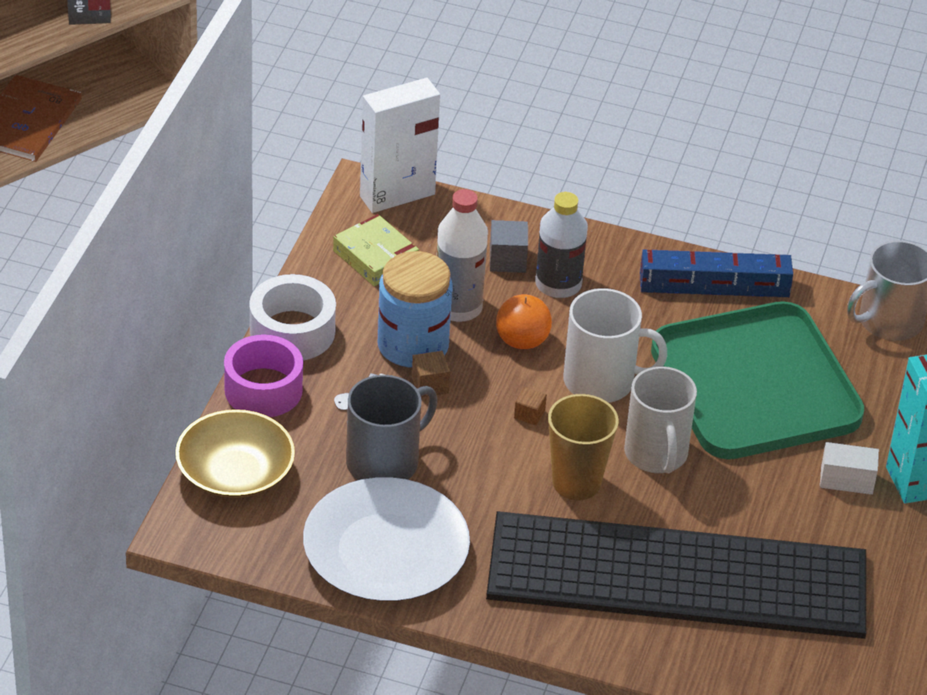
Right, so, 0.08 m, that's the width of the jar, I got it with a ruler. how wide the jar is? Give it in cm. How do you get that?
Actual span ≈ 8.0 cm (from the question)
There's nothing to calculate: the width is 8.0 cm.
